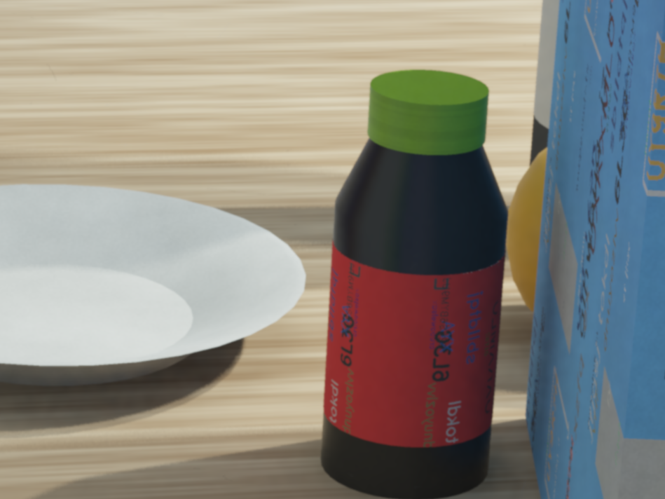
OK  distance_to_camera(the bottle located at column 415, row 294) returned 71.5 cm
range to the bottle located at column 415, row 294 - 71.5 cm
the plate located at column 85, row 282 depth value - 85.7 cm
